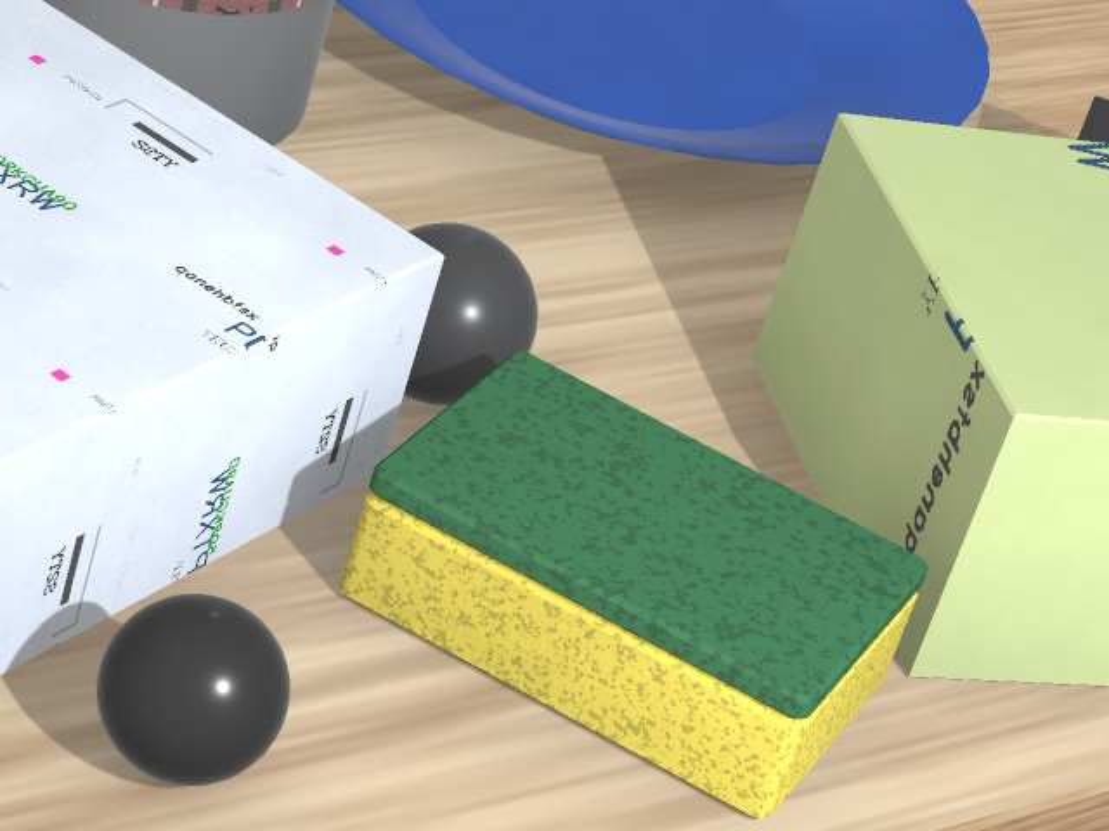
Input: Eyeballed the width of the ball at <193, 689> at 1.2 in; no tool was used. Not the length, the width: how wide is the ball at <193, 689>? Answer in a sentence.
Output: The width across the ball at <193, 689> works out to 1.3 in.
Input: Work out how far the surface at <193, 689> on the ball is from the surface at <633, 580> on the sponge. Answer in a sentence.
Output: Going straight from the surface at <193, 689> on the ball to the surface at <633, 580> on the sponge covers 3.9 in.
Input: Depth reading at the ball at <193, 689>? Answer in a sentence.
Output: The z-distance from the camera to the ball at <193, 689> is 26.1 in.
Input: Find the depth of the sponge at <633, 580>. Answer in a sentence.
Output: The sponge at <633, 580> is at a depth of 28.4 in.
